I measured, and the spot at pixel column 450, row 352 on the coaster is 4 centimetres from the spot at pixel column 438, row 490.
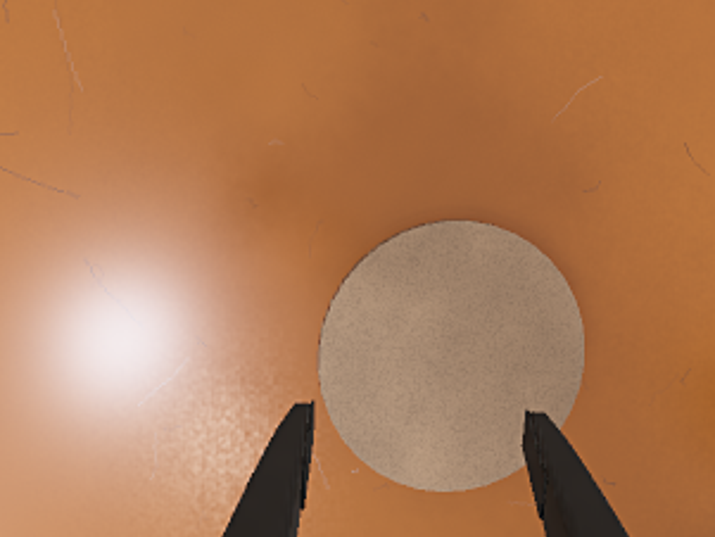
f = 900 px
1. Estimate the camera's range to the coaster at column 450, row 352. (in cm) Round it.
26 centimetres.
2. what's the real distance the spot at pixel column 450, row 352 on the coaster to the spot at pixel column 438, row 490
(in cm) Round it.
4 centimetres.
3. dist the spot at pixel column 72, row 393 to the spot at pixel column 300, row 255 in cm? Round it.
7 centimetres.
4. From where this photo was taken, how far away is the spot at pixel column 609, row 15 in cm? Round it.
25 centimetres.
